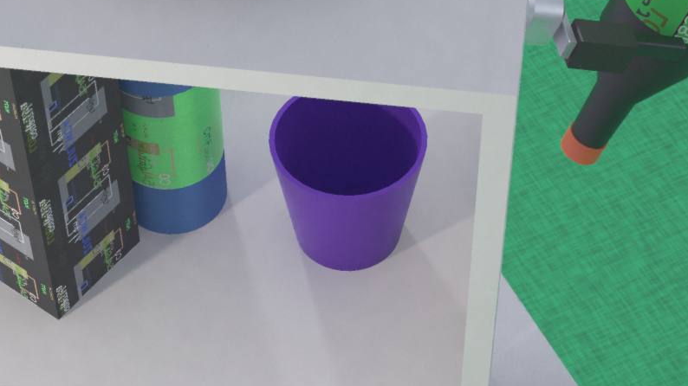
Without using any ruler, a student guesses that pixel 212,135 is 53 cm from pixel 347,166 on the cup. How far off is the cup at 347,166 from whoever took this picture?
Approximately 111.3 cm
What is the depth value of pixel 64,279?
Approximately 105.4 cm
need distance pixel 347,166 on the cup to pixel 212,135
Approximately 8.8 cm
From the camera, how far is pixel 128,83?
Approximately 101.6 cm
